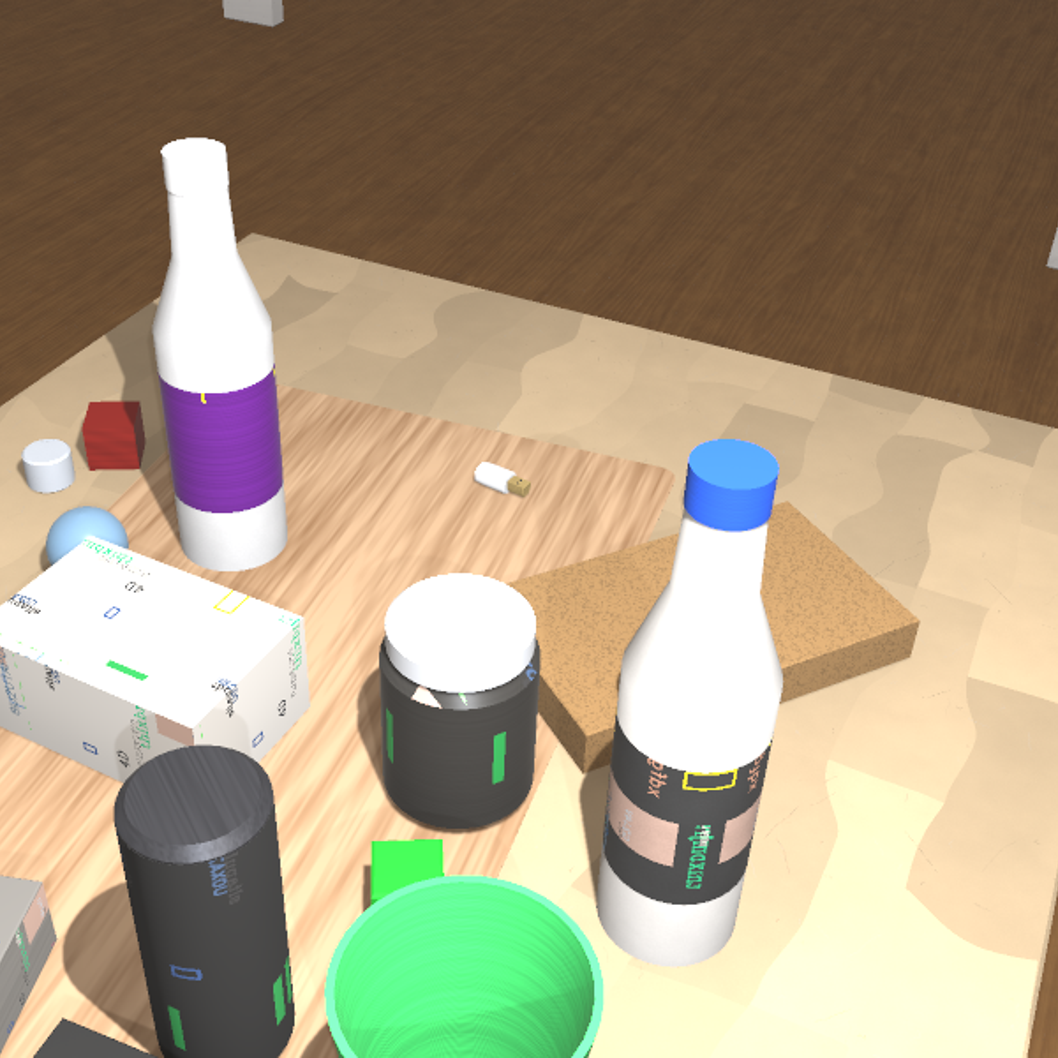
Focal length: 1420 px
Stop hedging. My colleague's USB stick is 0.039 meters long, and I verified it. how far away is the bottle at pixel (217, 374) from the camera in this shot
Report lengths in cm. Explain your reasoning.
True size ≈ 23.4 cm
Opposite edges: (187, 140), (243, 569)
Apparent size = √((243 − 187)² + (569 − 140)²) = 433 px
Distance from the camera = focal length × true size / apparent size = 1420 × 23.4 / 433 = 76.7 cm
